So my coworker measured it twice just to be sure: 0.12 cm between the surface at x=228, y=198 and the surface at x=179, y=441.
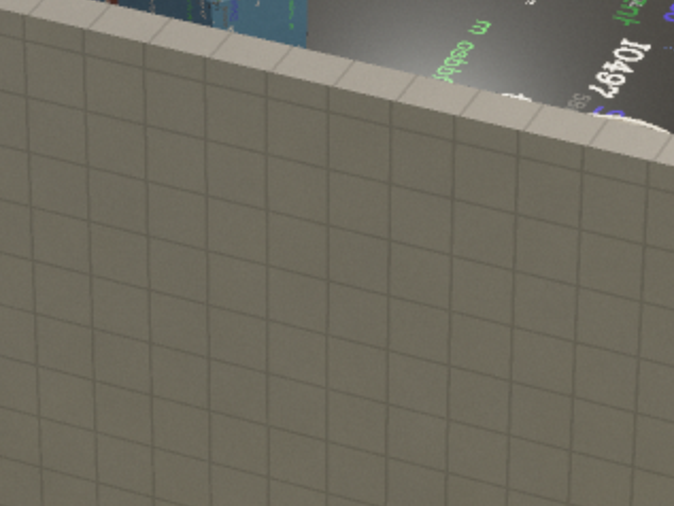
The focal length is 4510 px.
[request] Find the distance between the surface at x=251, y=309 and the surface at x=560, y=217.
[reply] 0.14 m
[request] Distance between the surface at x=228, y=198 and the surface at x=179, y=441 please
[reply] That 0.12 cm doesn't fit this picture. I'd estimate 0.12 m.
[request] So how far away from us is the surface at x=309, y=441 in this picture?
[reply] 1.73 m
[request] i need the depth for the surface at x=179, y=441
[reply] 1.76 m
